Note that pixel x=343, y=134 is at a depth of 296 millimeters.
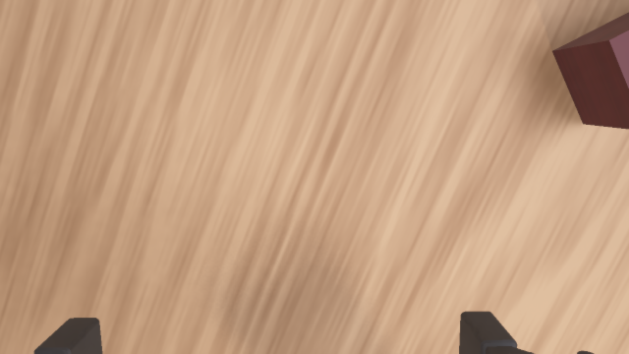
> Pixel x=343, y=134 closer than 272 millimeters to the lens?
no
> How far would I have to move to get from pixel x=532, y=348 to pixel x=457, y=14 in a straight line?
around 224 millimeters
